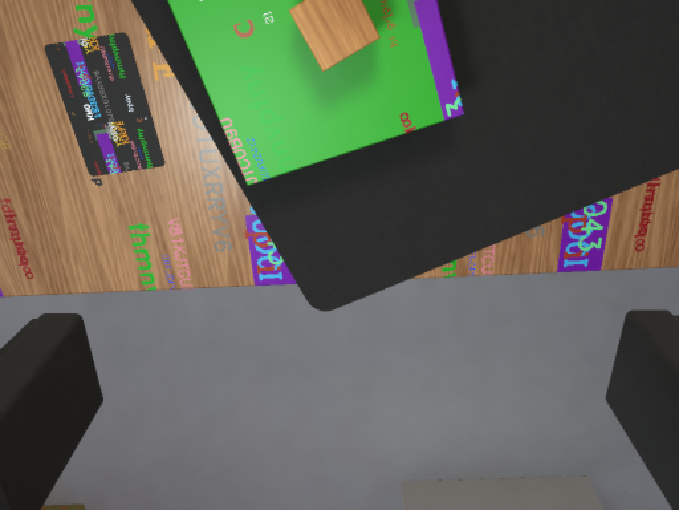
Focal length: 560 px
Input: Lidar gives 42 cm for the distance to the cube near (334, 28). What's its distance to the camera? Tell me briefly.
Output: The distance from the camera to the cube near (334, 28) is 42 cm.
